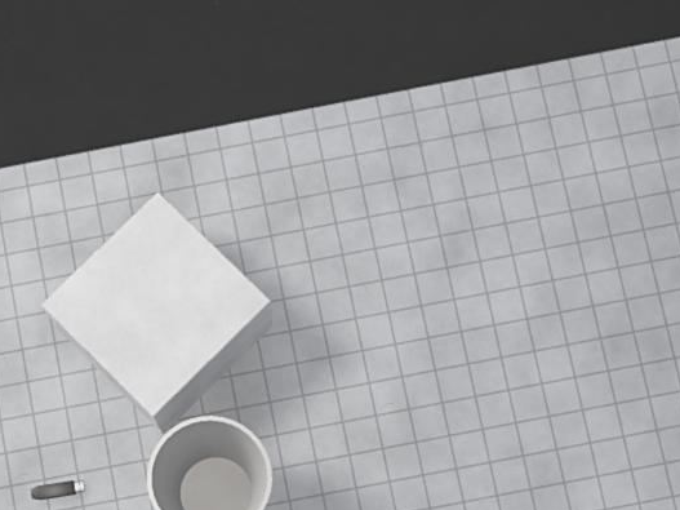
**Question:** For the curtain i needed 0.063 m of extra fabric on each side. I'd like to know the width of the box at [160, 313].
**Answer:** 0.124 m.

